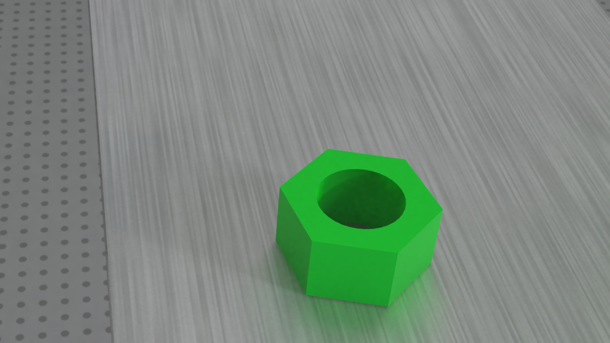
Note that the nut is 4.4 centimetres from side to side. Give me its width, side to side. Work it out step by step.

True size ≈ 4.4 cm (from the question)
Answer: 4.4 cm
